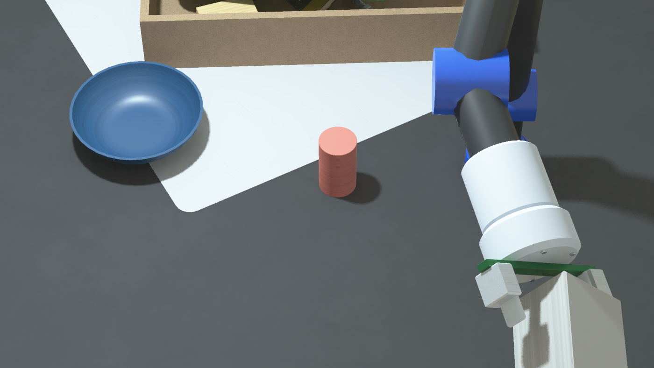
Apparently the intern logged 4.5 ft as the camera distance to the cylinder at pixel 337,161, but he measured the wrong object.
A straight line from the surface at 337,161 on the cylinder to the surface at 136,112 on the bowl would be 0.8 ft long.
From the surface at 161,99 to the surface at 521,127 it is 1.3 ft.
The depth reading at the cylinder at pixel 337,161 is 5.4 ft.
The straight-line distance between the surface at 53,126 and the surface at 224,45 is 0.7 ft.
